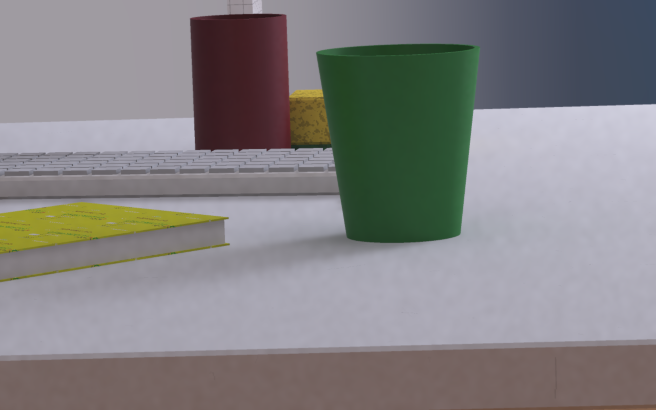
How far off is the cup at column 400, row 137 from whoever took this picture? 4.9 ft
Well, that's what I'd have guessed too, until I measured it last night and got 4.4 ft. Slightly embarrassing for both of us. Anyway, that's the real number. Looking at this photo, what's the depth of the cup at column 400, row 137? 4.4 ft
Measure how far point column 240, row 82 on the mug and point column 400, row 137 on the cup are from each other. 1.3 ft
